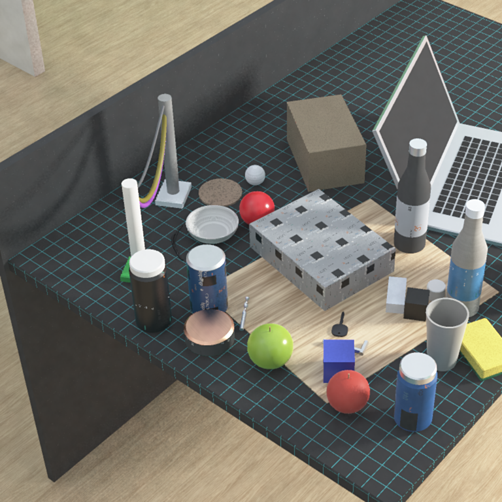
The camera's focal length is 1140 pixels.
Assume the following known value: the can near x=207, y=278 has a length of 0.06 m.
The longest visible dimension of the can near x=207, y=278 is 0.06 m.
